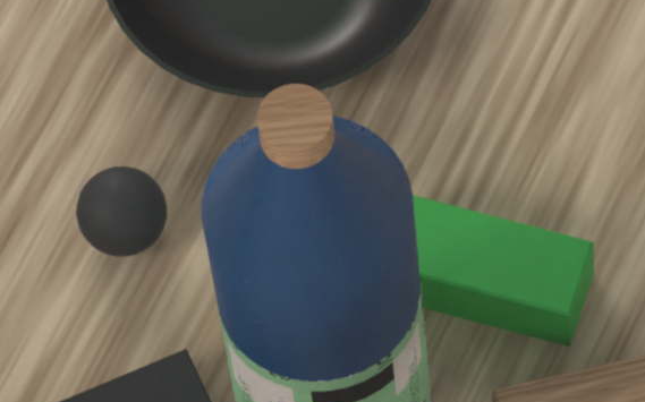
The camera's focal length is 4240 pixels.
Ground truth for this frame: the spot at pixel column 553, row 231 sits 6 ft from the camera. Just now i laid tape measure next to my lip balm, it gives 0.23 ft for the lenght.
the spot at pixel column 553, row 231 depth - 6 ft
